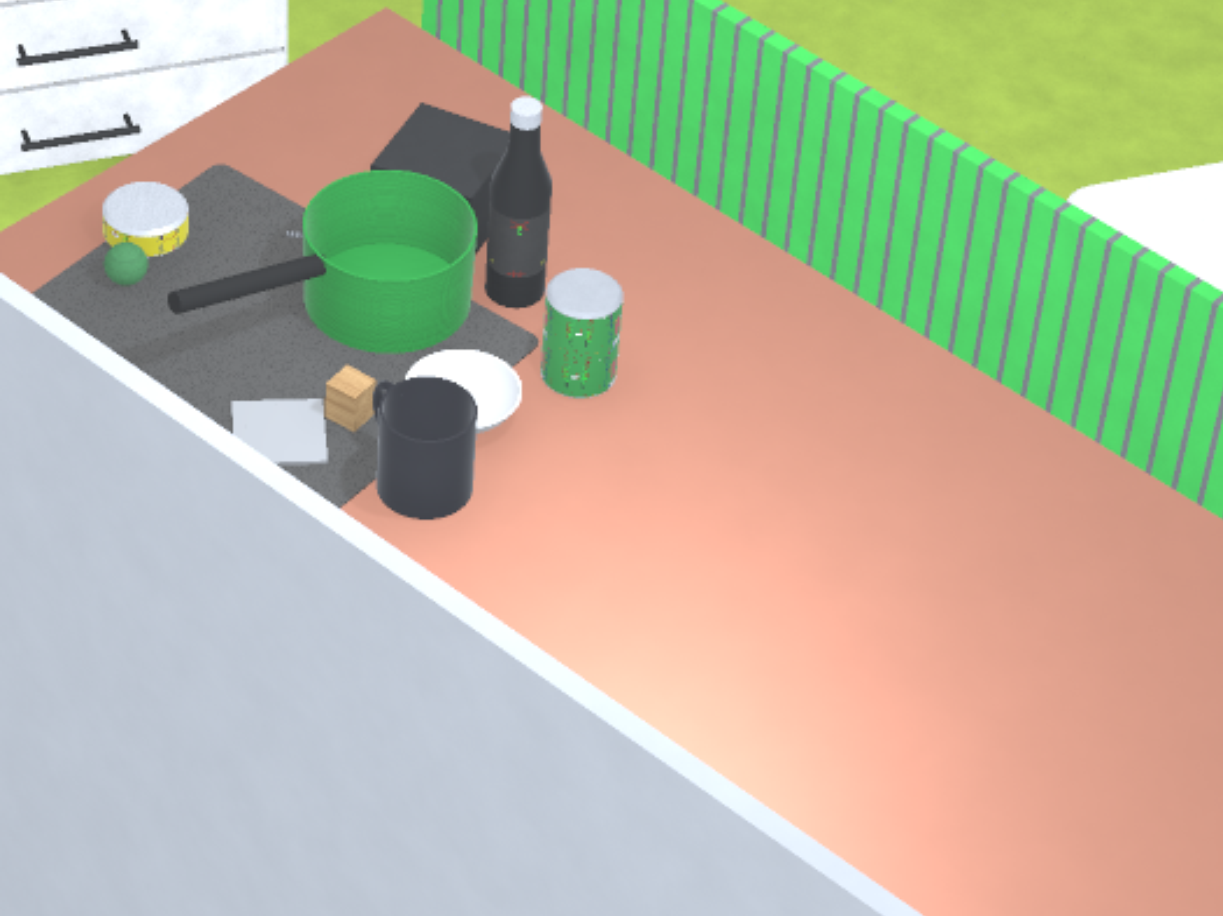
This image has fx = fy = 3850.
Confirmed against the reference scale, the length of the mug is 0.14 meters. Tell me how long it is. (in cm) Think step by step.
True span ~ 14.0 cm (your figure)
There's nothing to calculate: the length is 14.0 cm.
